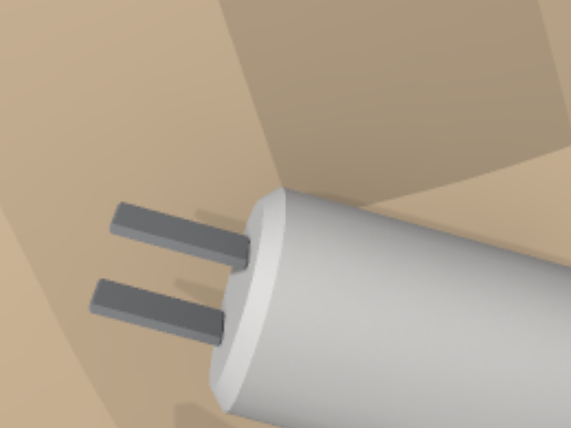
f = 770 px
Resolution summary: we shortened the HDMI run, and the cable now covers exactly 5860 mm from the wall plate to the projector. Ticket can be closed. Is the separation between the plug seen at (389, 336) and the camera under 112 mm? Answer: yes
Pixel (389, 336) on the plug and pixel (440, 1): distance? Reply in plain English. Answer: Estimated: 45 mm.
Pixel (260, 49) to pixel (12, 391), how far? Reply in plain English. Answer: Looks like 73 mm.
